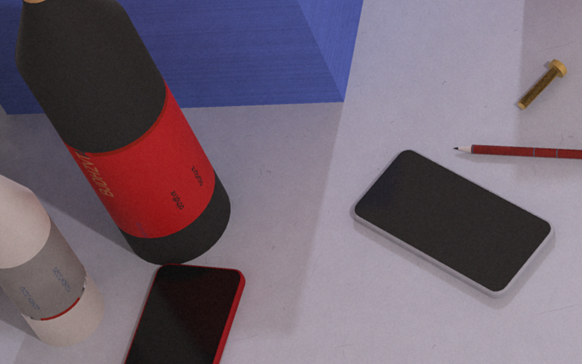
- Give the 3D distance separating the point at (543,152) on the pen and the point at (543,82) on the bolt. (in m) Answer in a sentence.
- My estimate is 0.06 m.
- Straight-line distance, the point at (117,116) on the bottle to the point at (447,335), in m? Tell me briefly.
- roughly 0.29 m
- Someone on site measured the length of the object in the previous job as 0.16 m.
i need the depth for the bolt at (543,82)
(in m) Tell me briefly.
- Somewhere near 1.76 m.
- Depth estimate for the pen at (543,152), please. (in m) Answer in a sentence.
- The camera is 1.73 m from the pen at (543,152).
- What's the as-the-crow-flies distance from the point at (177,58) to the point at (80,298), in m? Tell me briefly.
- Around 0.21 m.
